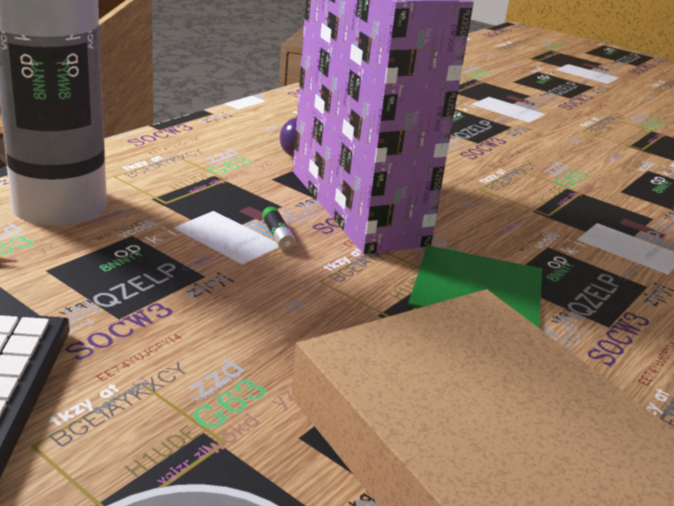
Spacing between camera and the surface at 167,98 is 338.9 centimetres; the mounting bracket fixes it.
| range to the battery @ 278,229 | 60.9 centimetres |
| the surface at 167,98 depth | 338.9 centimetres |
